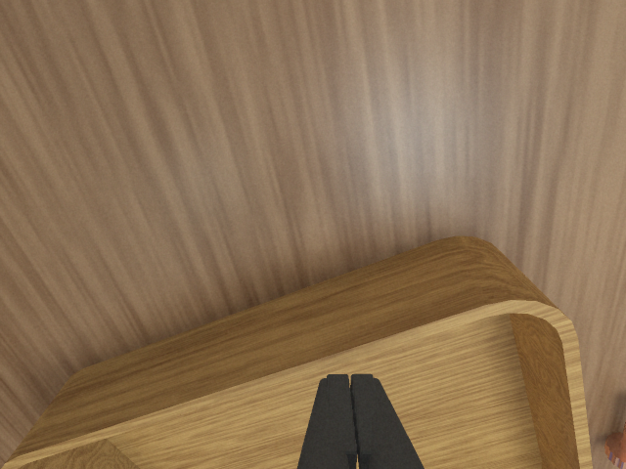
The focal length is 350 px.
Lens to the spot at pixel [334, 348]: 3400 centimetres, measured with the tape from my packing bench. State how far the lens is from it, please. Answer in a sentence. Roughly 14.1 centimetres. The 3400 centimetres figure must have the wrong number or unit.
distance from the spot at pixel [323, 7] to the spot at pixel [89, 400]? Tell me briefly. Approximately 21.5 centimetres.
